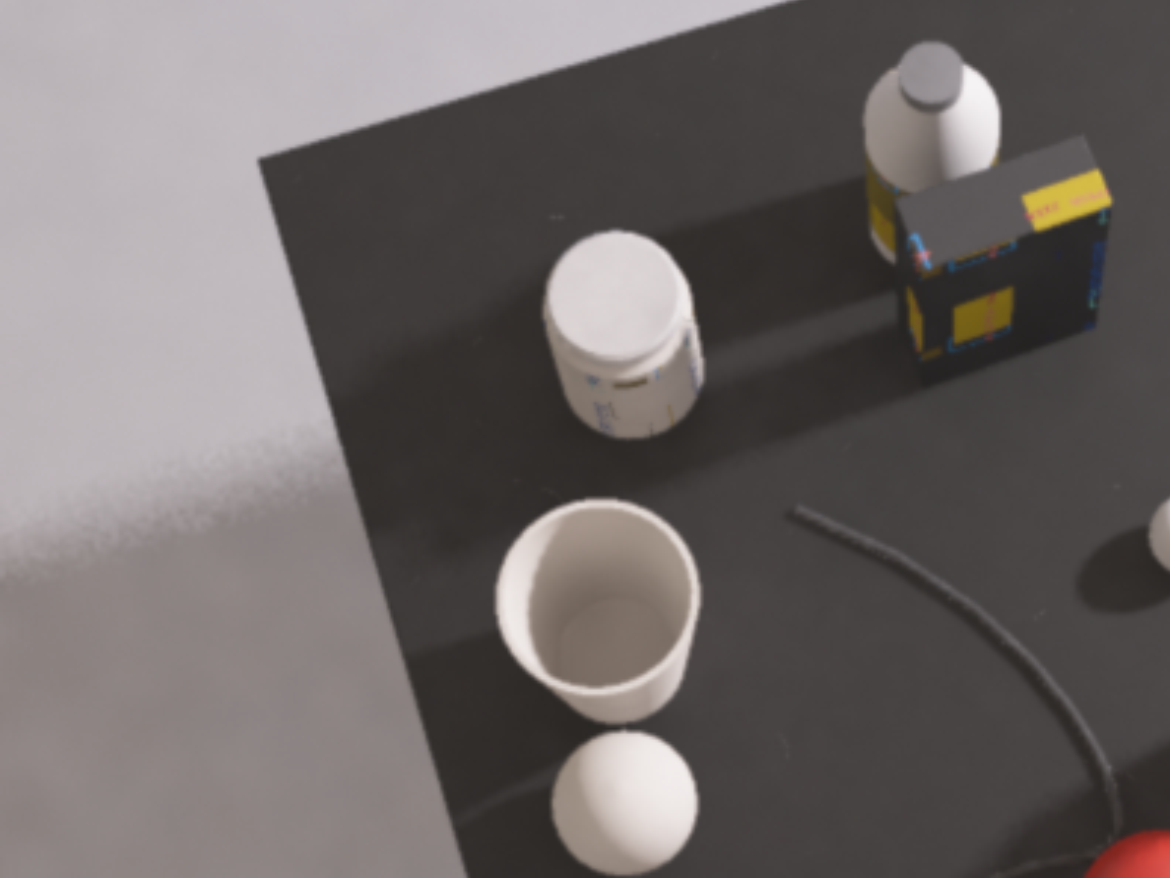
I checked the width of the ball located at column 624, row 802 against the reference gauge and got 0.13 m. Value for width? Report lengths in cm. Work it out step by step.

Actual span ≈ 13.0 cm (as stated)
So the width is 13.0 cm.
